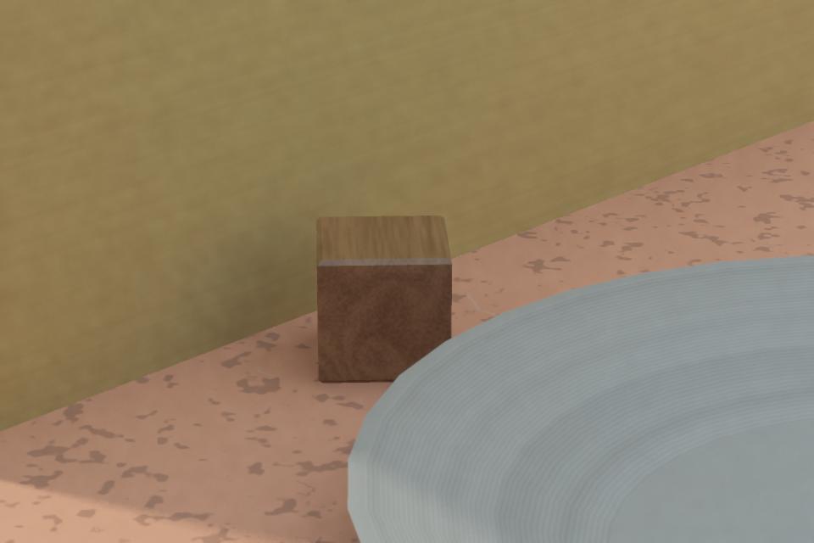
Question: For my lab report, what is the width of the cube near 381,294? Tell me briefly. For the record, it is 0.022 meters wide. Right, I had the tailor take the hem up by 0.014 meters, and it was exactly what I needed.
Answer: The width of the cube near 381,294 is 0.022 meters.

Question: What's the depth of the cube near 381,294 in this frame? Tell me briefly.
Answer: The depth of the cube near 381,294 is 0.377 meters.

